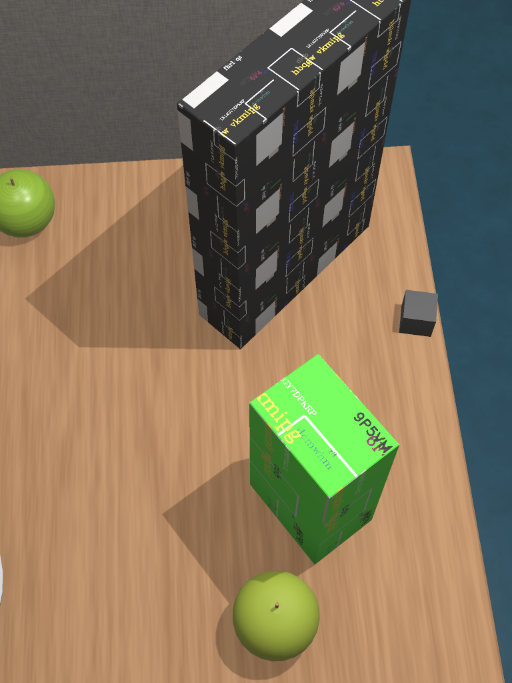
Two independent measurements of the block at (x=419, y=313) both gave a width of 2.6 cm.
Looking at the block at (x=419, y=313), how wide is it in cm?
2.6 cm

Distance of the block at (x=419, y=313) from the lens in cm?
Approx. 72.8 cm

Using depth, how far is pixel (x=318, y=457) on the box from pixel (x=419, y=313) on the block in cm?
Approx. 21.8 cm

